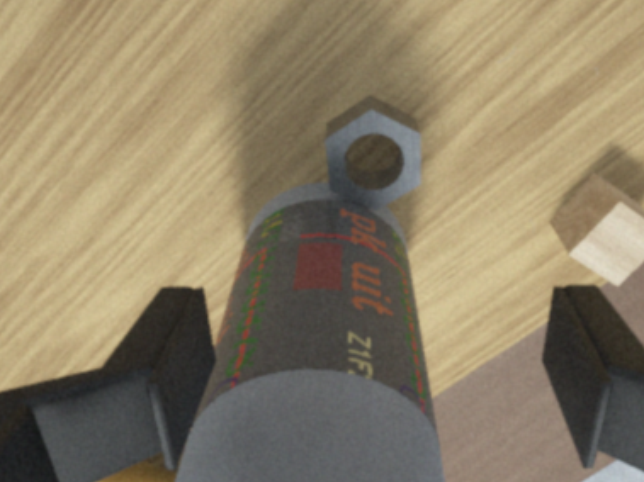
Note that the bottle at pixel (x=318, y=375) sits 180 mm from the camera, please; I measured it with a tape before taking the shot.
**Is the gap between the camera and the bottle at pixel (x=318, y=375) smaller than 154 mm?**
No

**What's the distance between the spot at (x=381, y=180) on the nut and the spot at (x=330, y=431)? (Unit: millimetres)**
151 mm

